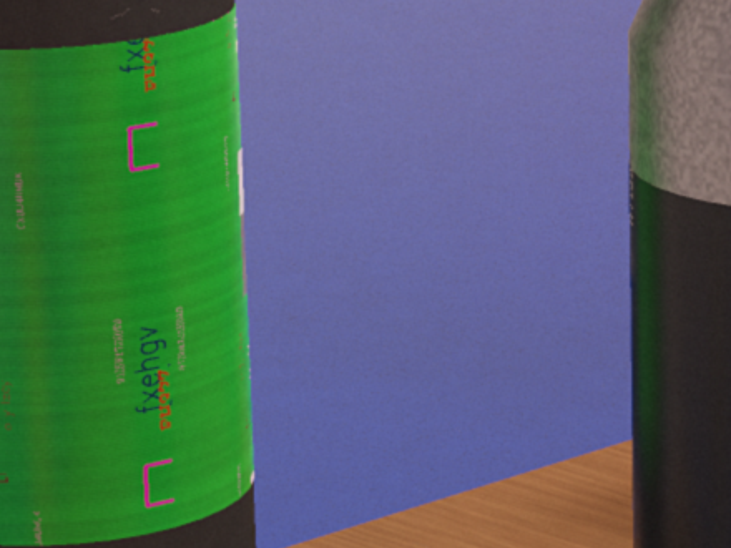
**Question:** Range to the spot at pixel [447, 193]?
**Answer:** Roughly 4.844 metres.

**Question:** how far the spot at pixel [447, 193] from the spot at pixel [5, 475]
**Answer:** Roughly 4.278 metres.

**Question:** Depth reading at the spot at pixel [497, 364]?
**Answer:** Roughly 4.106 metres.

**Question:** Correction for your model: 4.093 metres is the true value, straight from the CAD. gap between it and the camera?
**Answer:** 4.093 metres.

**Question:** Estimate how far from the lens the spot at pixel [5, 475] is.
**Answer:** Roughly 0.569 metres.

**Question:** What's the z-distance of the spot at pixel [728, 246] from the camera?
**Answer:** Roughly 0.49 metres.

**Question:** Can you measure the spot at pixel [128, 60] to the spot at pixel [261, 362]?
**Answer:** Roughly 3.572 metres.

